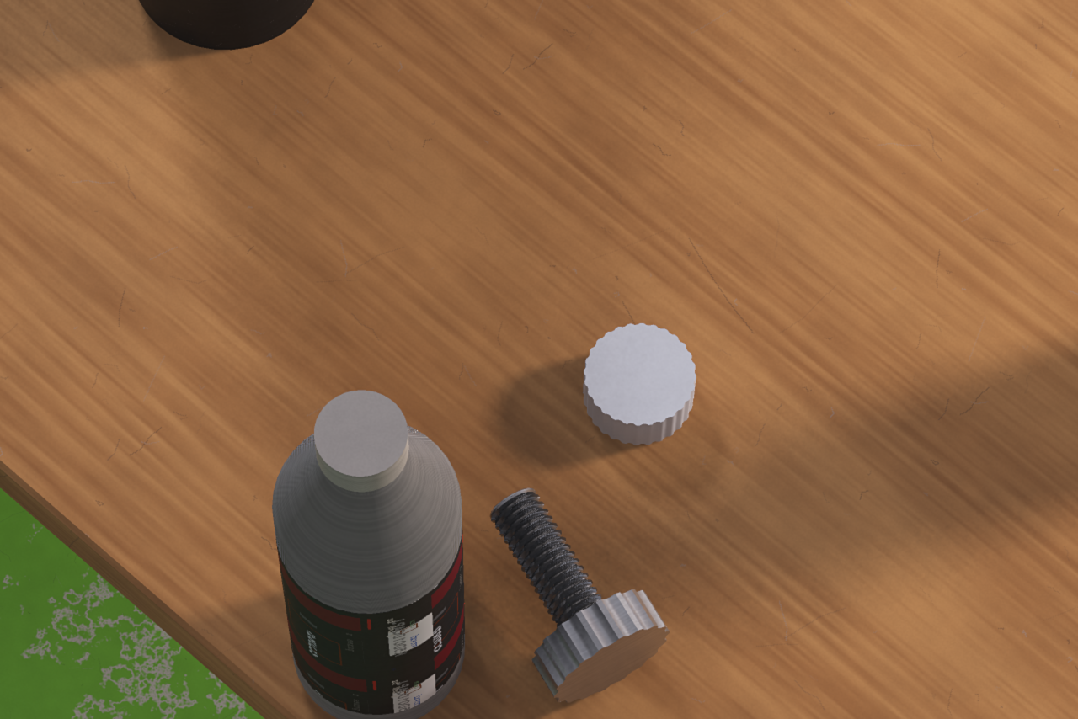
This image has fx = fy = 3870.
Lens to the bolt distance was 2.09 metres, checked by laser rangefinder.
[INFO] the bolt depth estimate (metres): 2.09
